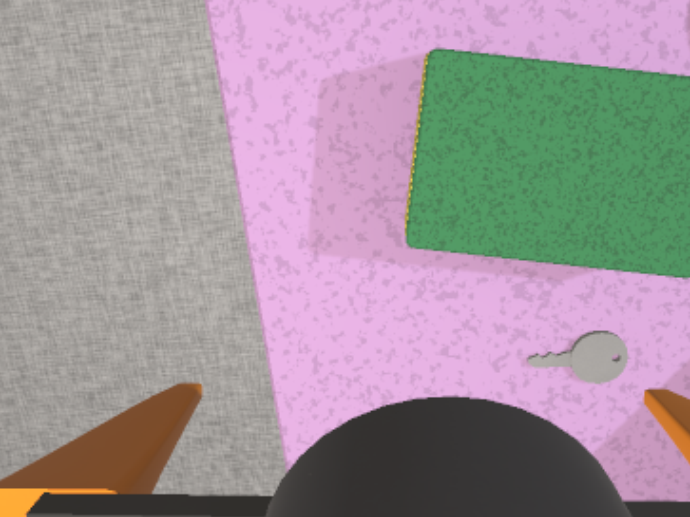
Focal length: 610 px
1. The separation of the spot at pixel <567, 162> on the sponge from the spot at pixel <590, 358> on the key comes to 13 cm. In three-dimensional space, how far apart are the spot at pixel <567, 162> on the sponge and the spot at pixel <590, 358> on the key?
13 cm
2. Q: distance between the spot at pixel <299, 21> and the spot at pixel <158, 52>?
88 cm
